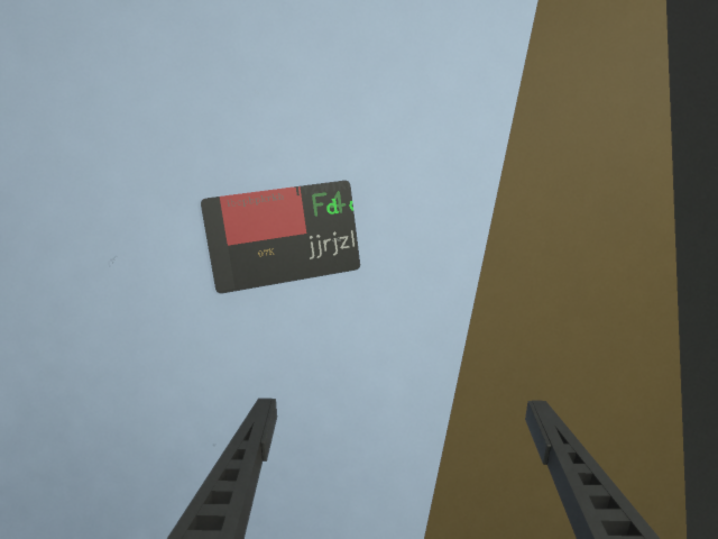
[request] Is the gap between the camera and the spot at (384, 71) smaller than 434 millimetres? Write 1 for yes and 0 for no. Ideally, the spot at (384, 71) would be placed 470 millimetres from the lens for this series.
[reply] 1.
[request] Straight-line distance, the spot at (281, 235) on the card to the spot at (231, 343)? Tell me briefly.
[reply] Around 68 millimetres, point to point.
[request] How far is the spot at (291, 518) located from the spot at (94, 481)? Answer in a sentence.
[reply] I get 117 millimetres.
